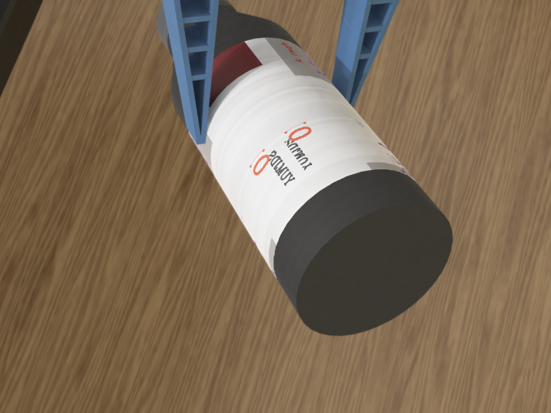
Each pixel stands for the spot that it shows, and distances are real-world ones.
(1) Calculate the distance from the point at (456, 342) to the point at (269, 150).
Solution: 111.2 cm
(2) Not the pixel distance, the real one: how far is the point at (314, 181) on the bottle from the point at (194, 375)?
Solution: 108.4 cm
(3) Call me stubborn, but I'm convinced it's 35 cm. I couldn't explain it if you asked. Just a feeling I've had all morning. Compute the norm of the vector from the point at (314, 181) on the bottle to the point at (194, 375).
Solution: 108.4 cm
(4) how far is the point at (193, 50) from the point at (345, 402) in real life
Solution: 108.2 cm
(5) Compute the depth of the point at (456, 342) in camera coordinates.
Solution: 130.2 cm
